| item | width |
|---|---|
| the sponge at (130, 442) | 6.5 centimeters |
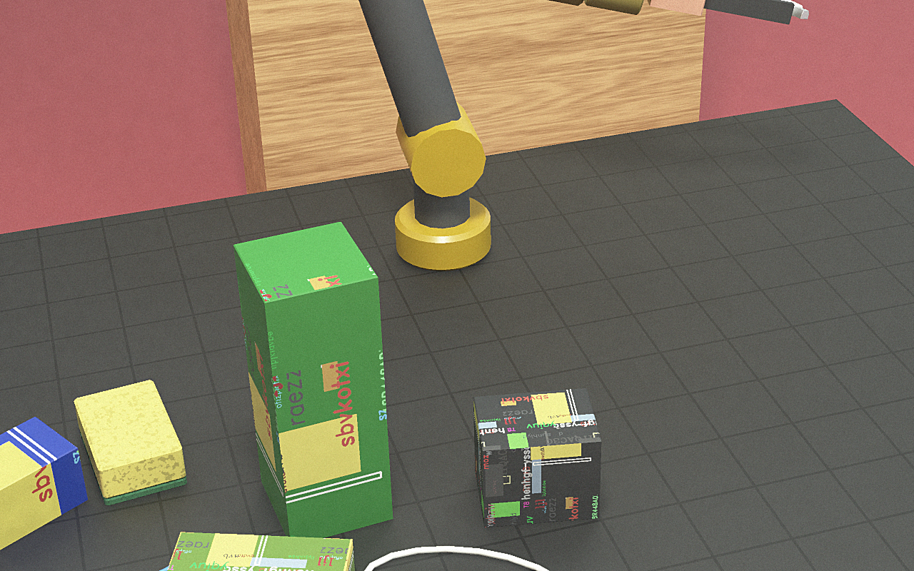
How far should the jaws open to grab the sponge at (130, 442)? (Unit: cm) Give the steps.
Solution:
Actual size = 6.5 cm (your figure)
No estimate is needed, so the answer is 6.5 cm.
